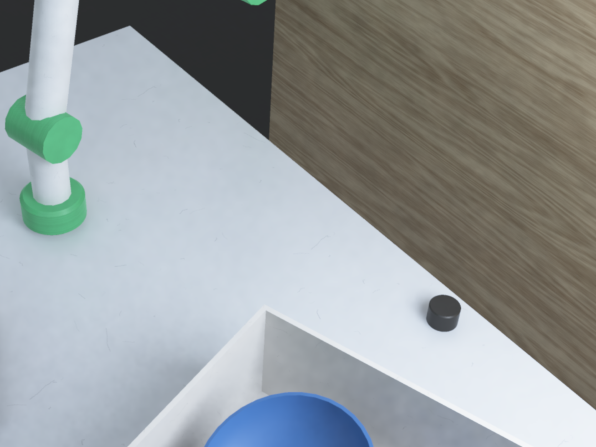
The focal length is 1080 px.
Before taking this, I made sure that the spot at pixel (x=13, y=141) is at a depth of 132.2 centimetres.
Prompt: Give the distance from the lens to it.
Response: 132.2 centimetres

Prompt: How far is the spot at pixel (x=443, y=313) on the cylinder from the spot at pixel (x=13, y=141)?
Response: 57.3 centimetres

